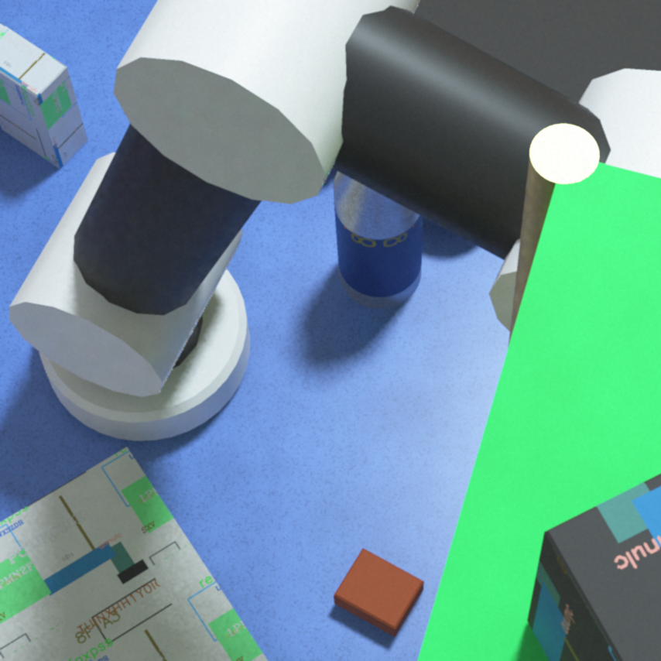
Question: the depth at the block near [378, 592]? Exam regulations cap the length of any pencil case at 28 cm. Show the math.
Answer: Actual size ≈ 4.0 cm
Endpoints: (346, 574), (411, 610)
Size in the image = √((411 - 346)² + (610 - 574)²) = 74 px
Focal length ≈ 1920 px
Depth = focal length × actual size / size in the image = 1920 × 4.0 / 74 = 103.8 cm
